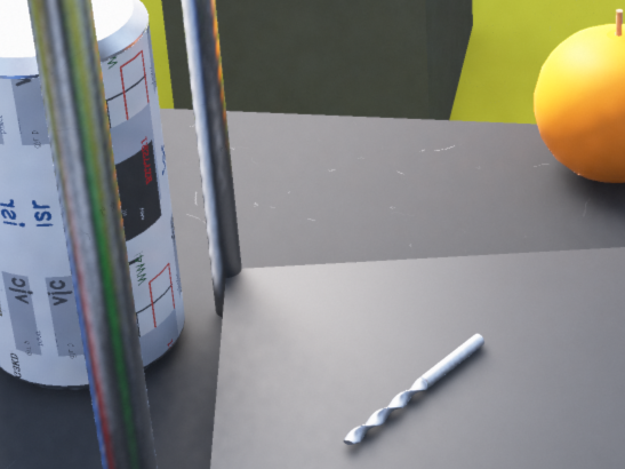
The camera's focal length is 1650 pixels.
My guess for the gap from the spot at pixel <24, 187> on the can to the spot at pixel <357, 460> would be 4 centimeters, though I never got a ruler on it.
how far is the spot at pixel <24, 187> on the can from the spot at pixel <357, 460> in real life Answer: Approximately 13 centimeters
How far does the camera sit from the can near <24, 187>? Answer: Approximately 50.9 centimeters
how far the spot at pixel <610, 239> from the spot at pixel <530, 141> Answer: Approximately 7.9 centimeters
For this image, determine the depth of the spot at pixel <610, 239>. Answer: Approximately 60.9 centimeters
